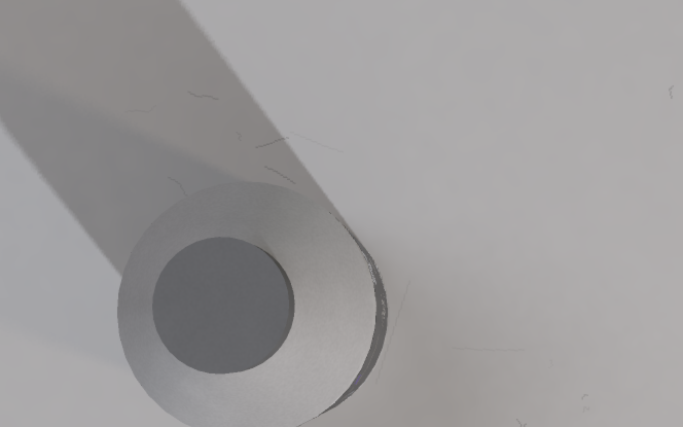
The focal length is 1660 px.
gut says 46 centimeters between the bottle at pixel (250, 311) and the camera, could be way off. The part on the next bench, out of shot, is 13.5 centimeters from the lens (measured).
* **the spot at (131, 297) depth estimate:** 40.4 centimeters
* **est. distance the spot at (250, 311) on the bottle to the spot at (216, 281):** 1 centimeter
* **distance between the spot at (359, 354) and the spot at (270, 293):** 4.6 centimeters
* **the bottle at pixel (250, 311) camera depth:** 36.6 centimeters
